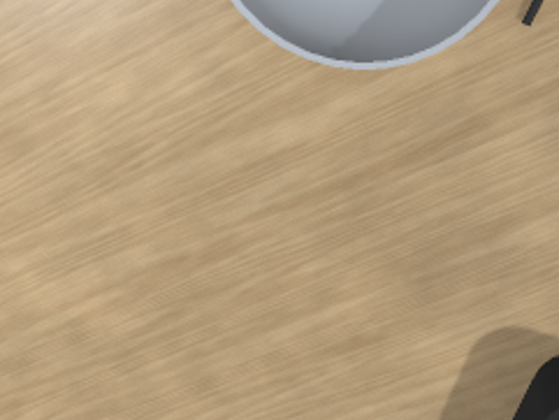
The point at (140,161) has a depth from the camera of 17.6 inches.
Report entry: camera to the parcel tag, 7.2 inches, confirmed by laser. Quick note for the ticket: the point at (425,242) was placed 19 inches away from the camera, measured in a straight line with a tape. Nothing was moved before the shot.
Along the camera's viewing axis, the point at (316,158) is 18.4 inches out.
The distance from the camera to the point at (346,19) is 16.4 inches.
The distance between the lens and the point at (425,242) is 19 inches.
